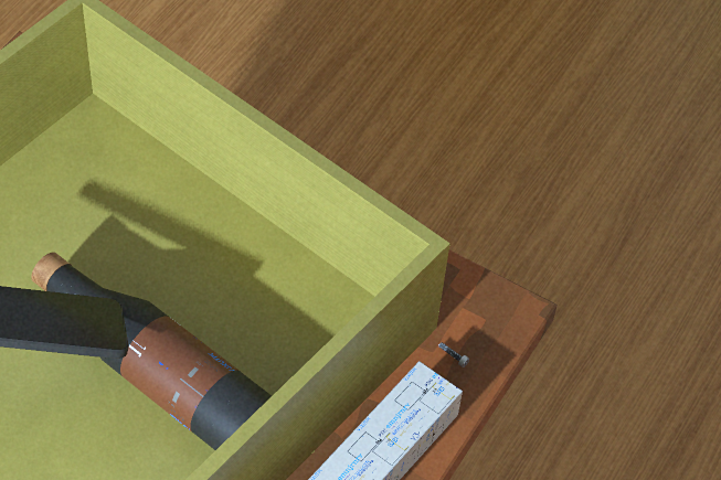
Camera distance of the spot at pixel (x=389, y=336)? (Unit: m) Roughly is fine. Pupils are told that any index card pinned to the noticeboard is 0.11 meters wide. approximately 1.3 meters
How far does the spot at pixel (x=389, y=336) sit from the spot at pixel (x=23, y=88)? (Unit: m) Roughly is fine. approximately 0.4 meters
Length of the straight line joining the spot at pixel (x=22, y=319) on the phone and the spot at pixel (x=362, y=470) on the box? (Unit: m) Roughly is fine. approximately 0.3 meters
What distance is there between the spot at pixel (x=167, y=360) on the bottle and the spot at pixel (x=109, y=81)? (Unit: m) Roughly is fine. approximately 0.3 meters
